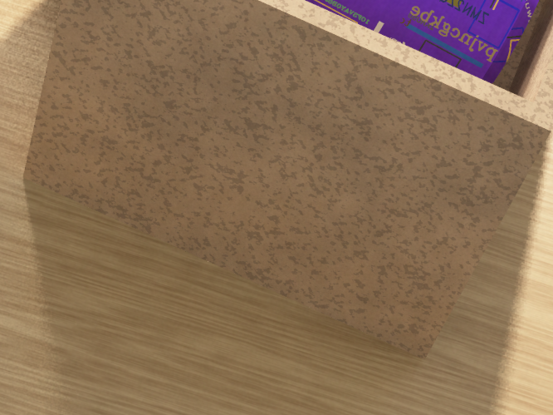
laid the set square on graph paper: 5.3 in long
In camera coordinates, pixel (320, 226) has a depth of 33.1 in.
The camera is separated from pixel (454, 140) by 30.5 in.
